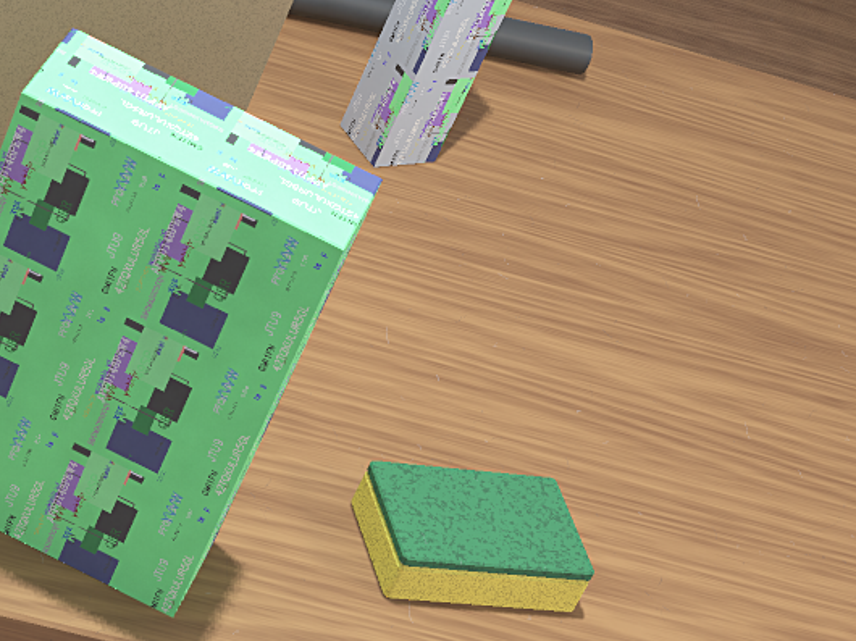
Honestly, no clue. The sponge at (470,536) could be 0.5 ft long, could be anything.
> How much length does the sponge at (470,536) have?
0.4 ft
